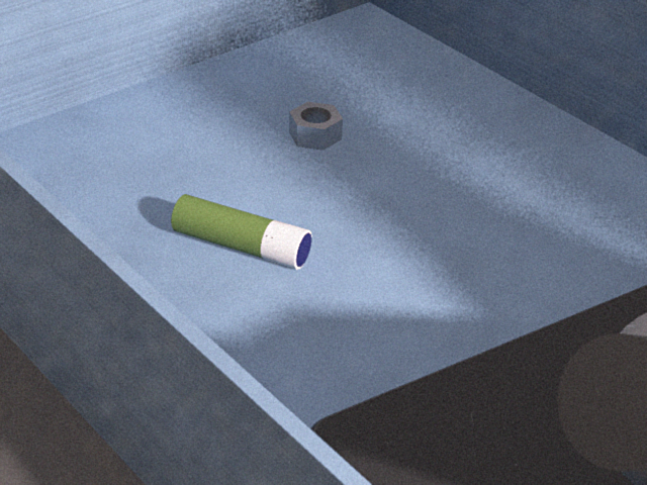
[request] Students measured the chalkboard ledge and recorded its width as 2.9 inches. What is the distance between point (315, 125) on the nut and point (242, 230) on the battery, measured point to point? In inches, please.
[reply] 3.1 inches
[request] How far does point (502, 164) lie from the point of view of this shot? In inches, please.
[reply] 20 inches
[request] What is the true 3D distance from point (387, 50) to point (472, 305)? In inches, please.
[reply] 7.2 inches
